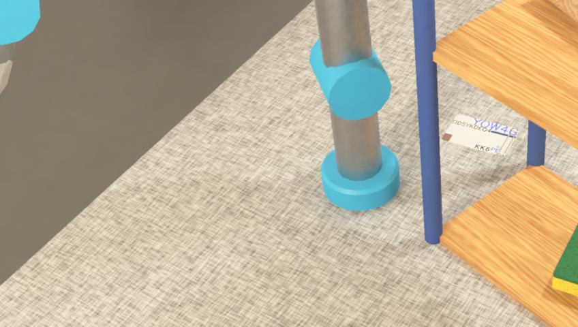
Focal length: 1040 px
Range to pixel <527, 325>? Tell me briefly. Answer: 44 inches or so.
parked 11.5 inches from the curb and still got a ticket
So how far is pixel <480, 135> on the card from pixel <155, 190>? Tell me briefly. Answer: Somewhere around 16.7 inches.
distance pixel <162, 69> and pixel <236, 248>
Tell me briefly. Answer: The distance is about 55.2 inches.
